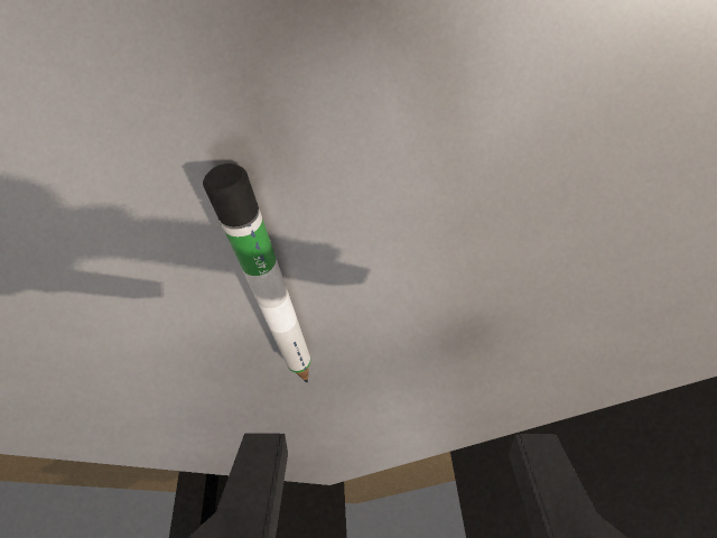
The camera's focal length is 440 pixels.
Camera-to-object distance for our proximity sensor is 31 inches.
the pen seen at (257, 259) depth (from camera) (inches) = 5
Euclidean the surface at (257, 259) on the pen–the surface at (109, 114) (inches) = 2
